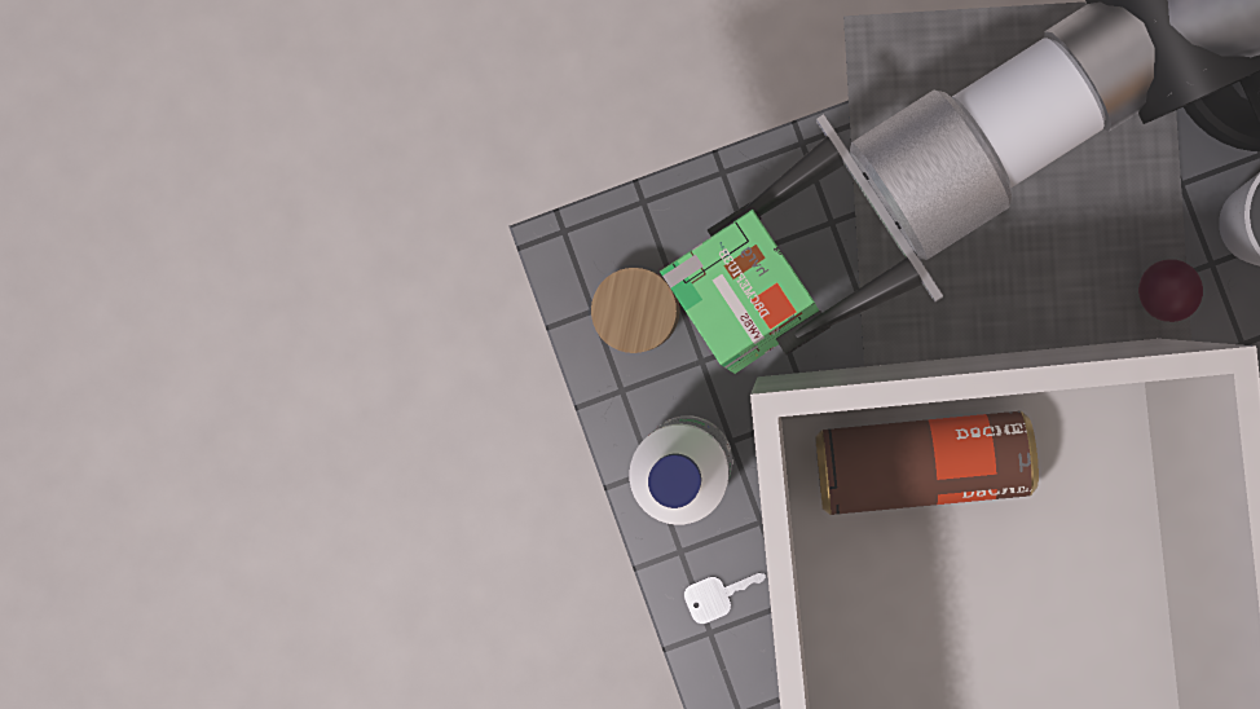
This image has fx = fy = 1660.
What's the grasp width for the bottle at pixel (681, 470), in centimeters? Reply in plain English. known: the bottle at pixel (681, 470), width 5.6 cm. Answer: 5.6 cm
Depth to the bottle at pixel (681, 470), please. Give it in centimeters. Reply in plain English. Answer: 79.1 cm.
